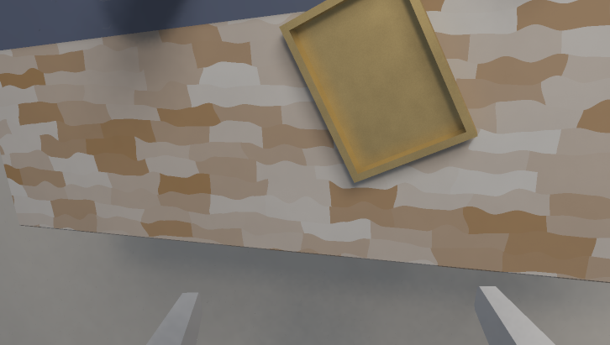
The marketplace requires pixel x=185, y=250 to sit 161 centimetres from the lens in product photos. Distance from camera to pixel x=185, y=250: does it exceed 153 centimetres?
no
